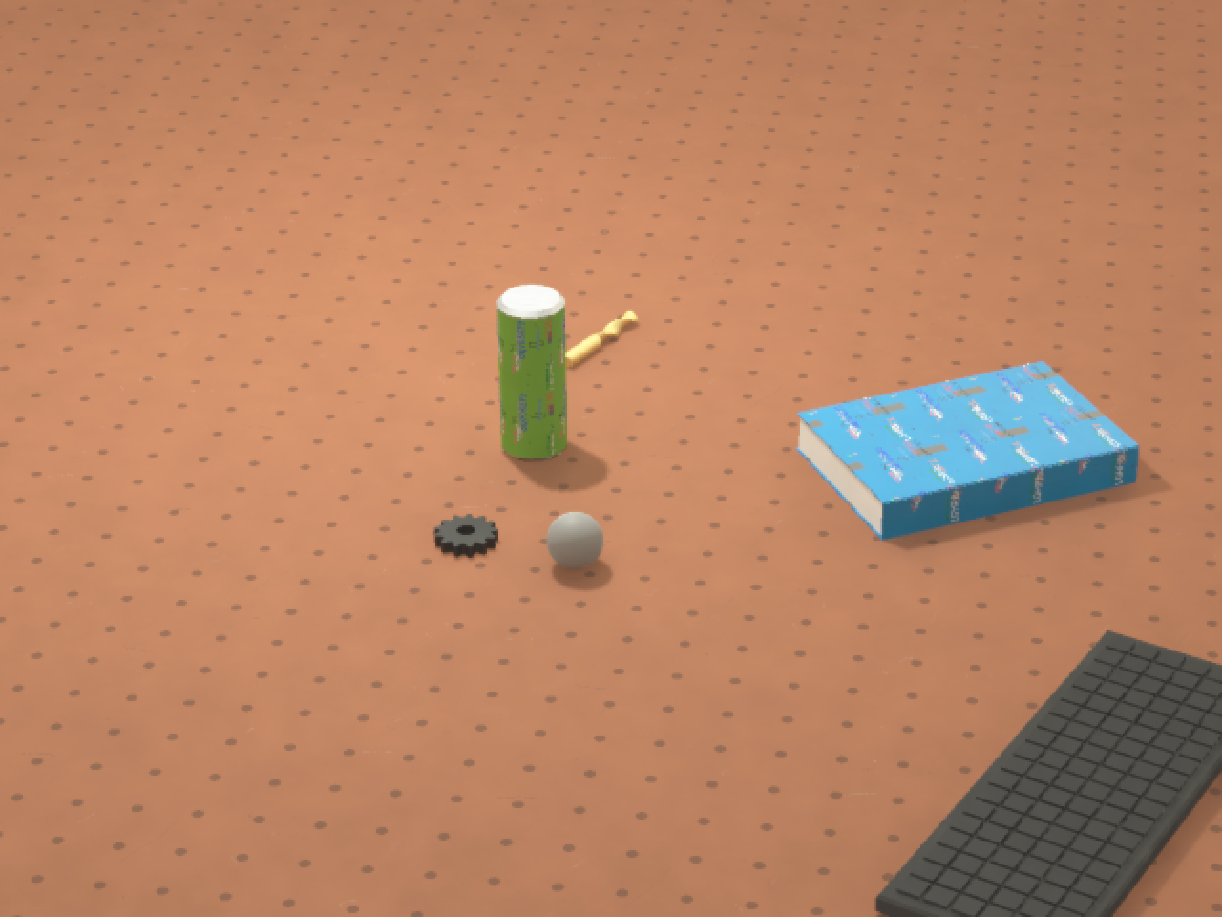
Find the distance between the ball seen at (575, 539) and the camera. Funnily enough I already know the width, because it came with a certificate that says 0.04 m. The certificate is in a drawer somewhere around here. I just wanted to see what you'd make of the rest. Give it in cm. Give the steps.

True size = 4.0 cm (given)
Edge pixels: (547, 540), (602, 540)
Apparent size = 602 - 547 = 55 px
Focal length ≈ 3050 px
Distance = focal length * true size / apparent size = 3050 * 4.0 / 55 = 221.8 cm
